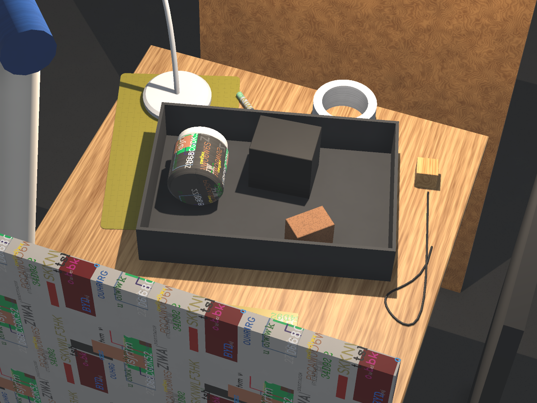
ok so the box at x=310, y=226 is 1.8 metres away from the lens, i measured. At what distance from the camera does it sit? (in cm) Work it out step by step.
Distance from the camera = 180.0 cm, as given
There's nothing to calculate: the depth is 180.0 cm.
